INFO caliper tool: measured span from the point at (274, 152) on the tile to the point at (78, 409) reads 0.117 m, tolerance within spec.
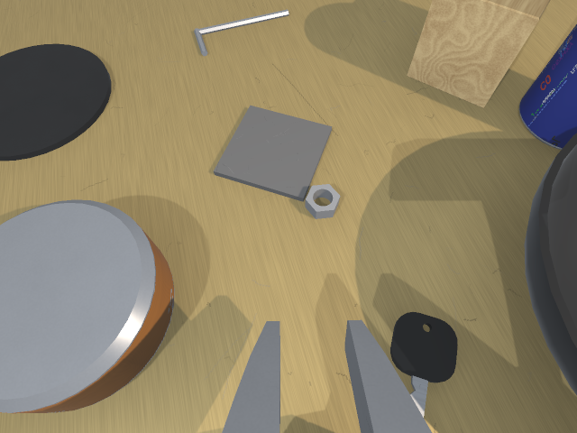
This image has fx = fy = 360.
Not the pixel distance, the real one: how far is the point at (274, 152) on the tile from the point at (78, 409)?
Straight line: 0.117 m.
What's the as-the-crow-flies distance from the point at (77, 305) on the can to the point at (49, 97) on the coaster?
I get 0.125 m.
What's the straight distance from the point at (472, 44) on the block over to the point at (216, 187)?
It comes to 0.126 m.
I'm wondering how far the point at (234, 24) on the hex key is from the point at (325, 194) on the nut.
I get 0.123 m.
